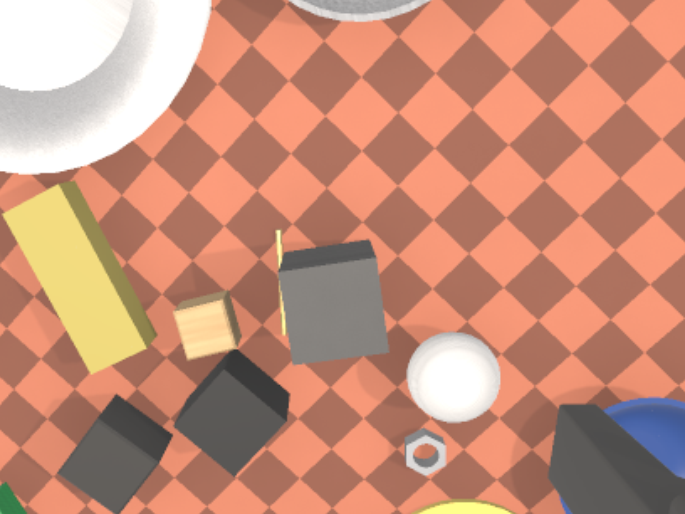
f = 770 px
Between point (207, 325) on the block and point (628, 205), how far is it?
~205 millimetres
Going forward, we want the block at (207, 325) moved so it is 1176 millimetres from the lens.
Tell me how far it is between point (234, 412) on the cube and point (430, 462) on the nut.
~109 millimetres
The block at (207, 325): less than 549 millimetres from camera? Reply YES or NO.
YES
